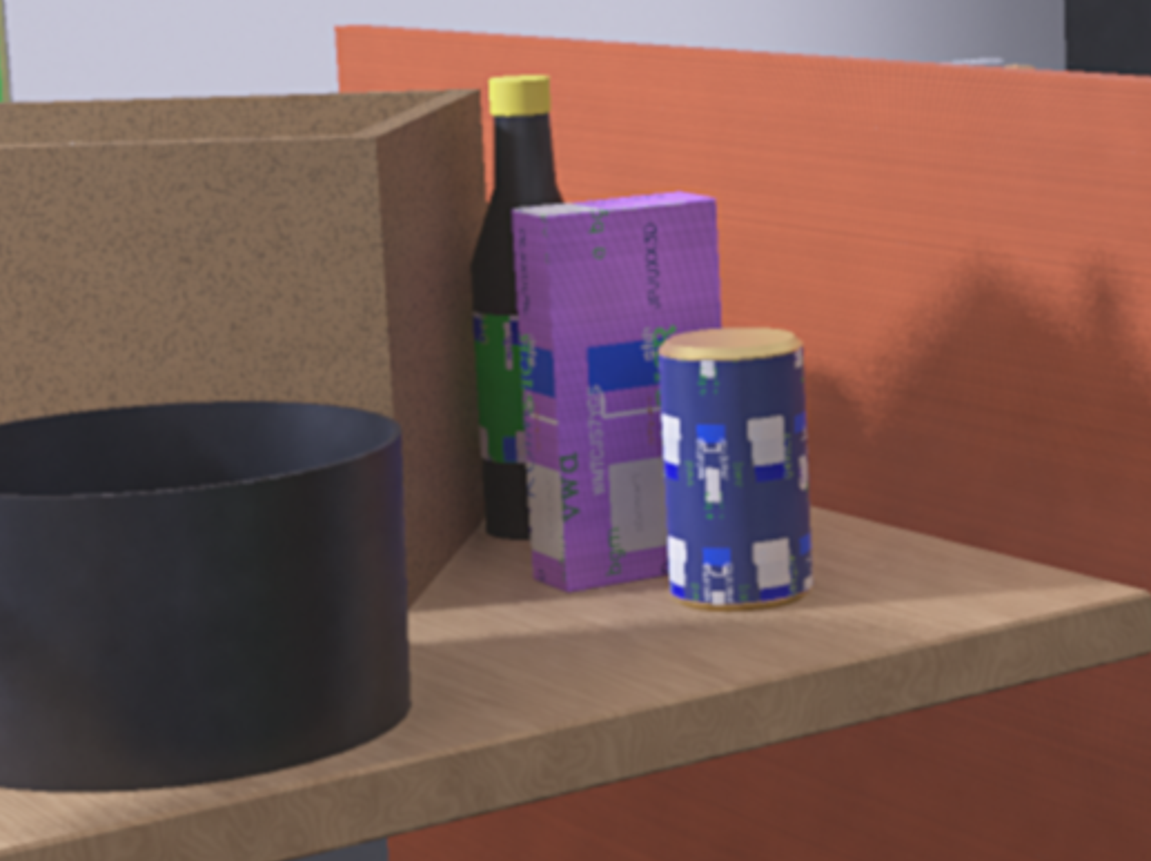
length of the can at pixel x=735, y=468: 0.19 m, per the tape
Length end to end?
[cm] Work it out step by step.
Real span ~ 19.0 cm, as given
No estimate is needed, so the answer is 19.0 cm.
